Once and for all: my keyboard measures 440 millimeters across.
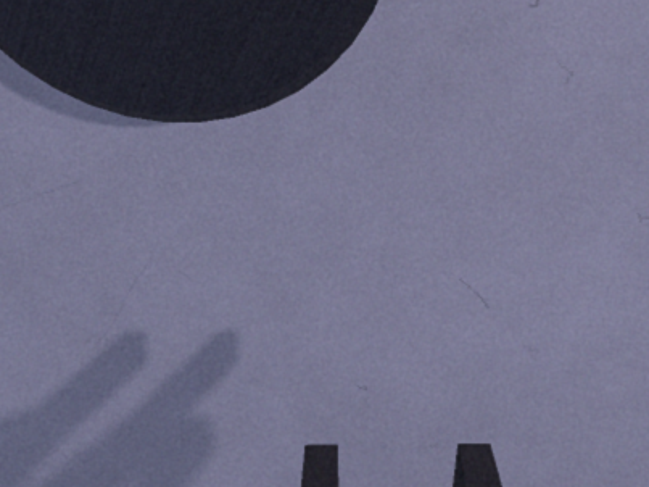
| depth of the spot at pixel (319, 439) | 278 millimeters. |
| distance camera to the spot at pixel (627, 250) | 223 millimeters. |
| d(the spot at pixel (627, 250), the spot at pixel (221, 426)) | 144 millimeters. |
